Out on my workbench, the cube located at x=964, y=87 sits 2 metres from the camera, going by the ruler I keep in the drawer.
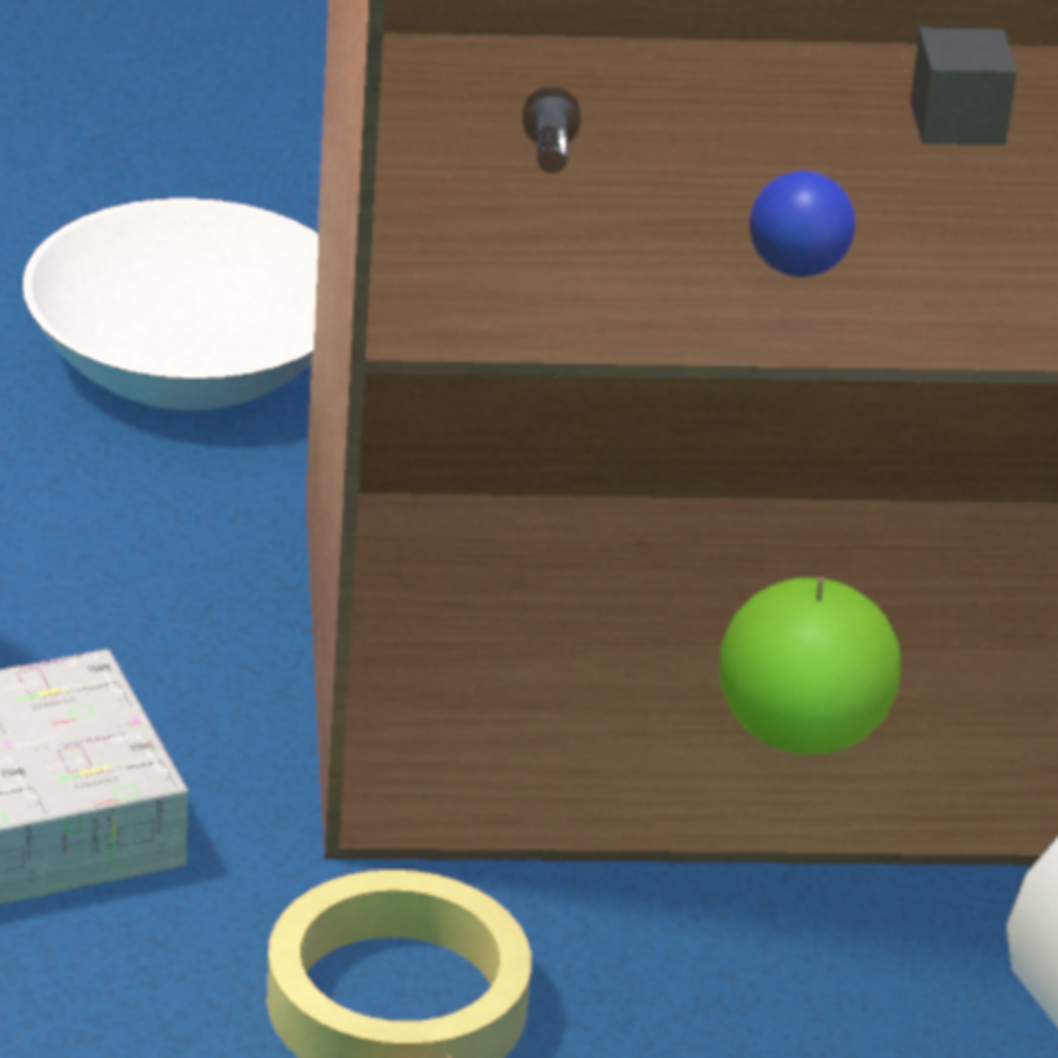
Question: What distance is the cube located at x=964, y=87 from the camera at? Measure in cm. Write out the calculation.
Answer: Distance from the camera = 200.0 cm (given)
So the depth is 200.0 cm.
